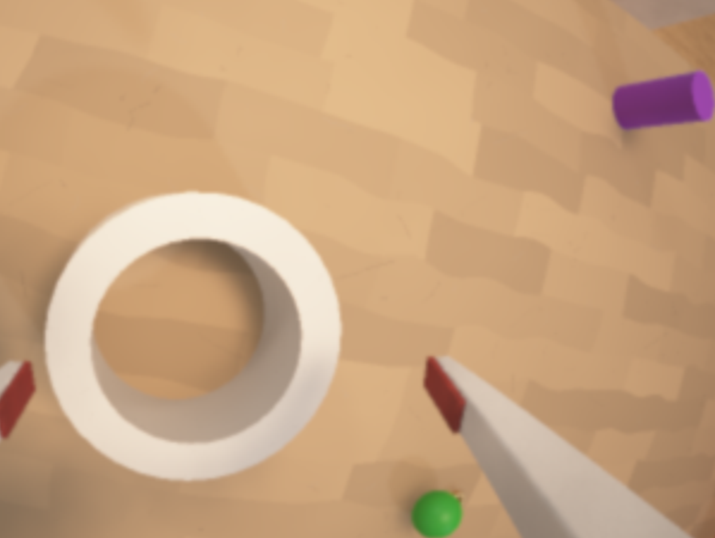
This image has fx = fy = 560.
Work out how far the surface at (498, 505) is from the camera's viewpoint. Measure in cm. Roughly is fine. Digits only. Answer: 33
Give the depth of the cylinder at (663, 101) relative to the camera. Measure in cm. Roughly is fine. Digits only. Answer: 30
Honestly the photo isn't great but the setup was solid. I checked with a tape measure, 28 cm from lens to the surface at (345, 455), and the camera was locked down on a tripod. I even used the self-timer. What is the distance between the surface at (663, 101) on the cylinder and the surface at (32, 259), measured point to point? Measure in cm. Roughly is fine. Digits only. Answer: 36
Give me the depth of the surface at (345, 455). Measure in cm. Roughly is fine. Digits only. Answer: 28
